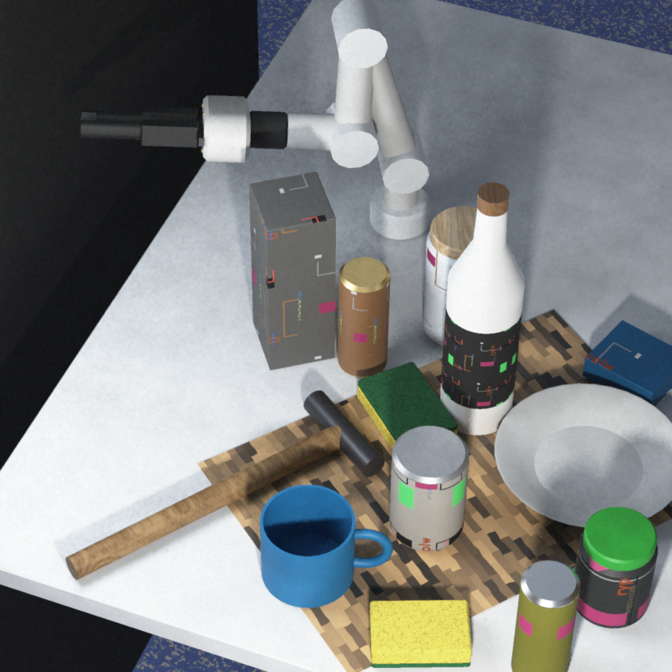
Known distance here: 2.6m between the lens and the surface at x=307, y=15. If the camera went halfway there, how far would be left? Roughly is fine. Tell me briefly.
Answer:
That would be 1.3m.
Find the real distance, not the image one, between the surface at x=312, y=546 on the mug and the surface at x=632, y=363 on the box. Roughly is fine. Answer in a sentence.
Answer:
Measured in 3D, the distance from the surface at x=312, y=546 on the mug to the surface at x=632, y=363 on the box is 0.4m.
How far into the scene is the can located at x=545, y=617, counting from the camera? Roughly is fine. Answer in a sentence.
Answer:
The range from the camera to the can located at x=545, y=617 is 1.8m.
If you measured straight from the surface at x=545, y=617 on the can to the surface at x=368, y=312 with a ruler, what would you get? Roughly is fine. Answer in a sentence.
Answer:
In the real scene, the surface at x=545, y=617 on the can and the surface at x=368, y=312 are separated by 0.4m, point to point.
